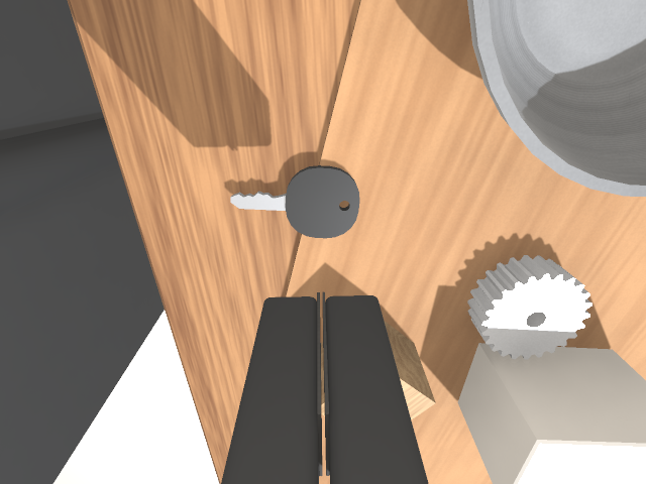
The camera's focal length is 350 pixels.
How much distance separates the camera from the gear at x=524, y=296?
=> 13.3 centimetres.
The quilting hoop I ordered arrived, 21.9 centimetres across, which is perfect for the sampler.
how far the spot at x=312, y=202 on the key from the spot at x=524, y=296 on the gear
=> 8.9 centimetres.
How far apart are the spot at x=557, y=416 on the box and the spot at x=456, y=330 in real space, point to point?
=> 4.7 centimetres.
